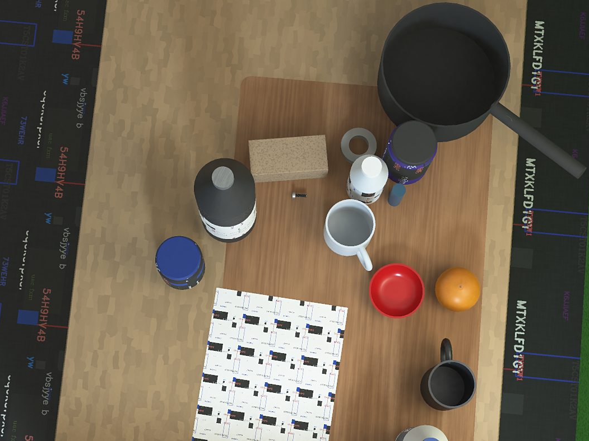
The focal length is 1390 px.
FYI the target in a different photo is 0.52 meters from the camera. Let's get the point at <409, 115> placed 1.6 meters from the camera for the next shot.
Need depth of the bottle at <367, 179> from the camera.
~2.09 meters
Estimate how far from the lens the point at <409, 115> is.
~2.13 meters
